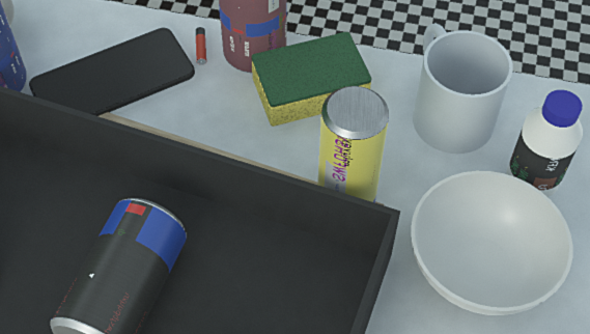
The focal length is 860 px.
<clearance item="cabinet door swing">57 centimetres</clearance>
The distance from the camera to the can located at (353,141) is 67 centimetres.
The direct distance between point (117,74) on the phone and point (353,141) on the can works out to 30 centimetres.
